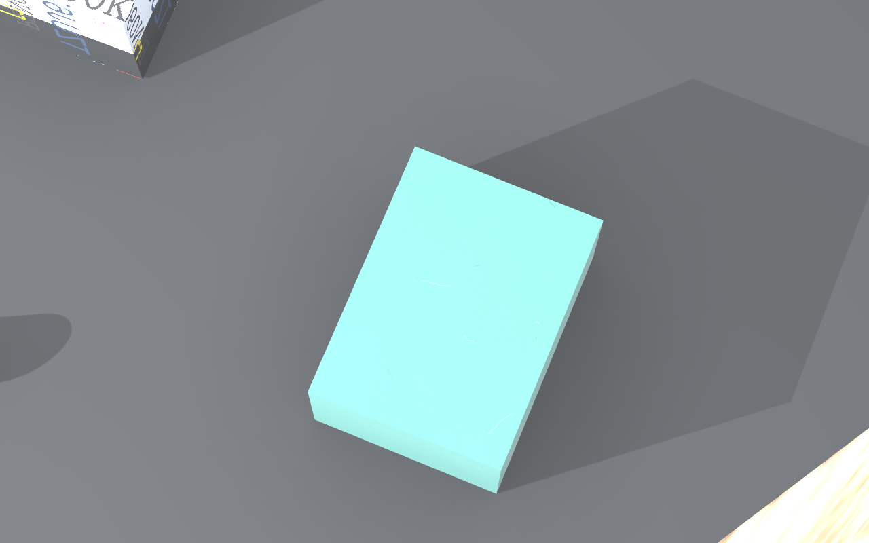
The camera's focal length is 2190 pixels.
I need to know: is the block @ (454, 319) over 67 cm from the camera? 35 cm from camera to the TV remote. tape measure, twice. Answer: no
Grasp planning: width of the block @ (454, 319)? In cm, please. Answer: 4.9
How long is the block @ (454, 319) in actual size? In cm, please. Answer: 7
